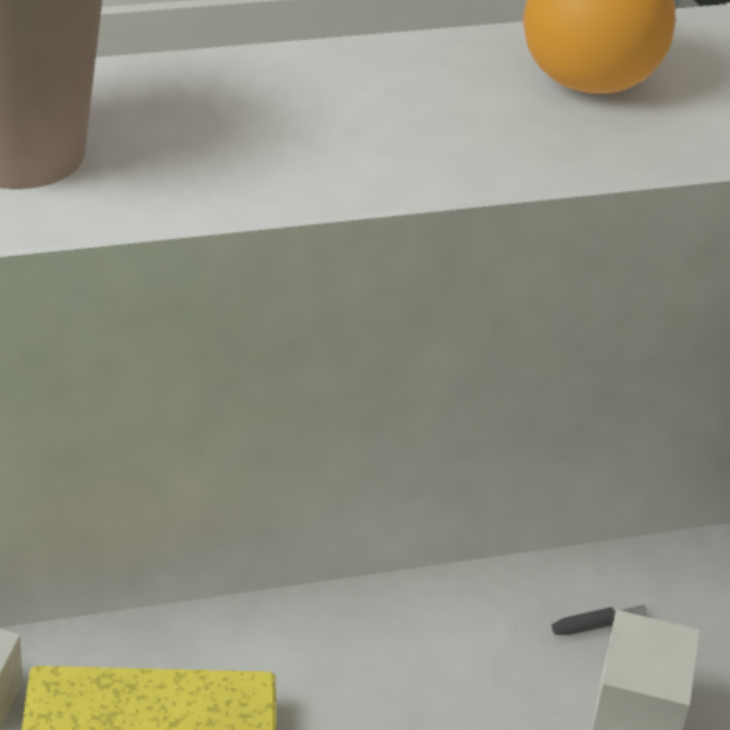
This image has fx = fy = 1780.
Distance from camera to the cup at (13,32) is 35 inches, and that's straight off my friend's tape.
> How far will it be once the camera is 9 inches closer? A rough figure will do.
That comes to 26 inches.
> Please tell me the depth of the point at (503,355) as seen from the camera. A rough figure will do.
Depth: 42 inches.
